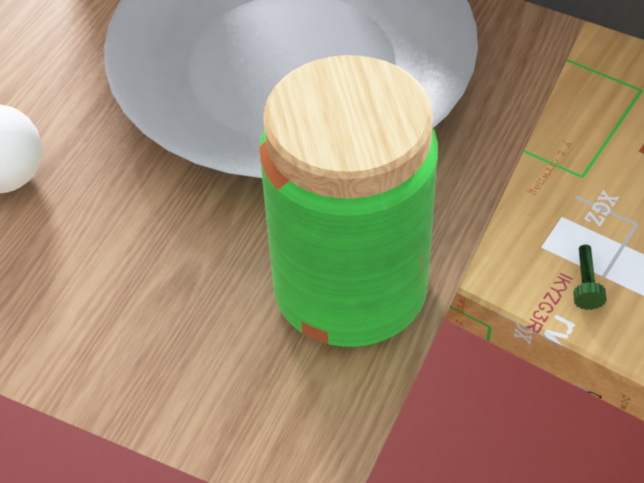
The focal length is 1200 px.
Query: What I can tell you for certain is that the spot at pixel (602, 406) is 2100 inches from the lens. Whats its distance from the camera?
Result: That 2100 inches doesn't fit this picture. I'd estimate 46.9 inches.
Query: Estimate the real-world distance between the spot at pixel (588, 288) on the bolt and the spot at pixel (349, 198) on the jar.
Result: 5.5 inches
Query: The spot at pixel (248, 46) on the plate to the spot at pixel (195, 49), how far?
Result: 1.1 inches
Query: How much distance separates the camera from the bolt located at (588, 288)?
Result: 20.9 inches
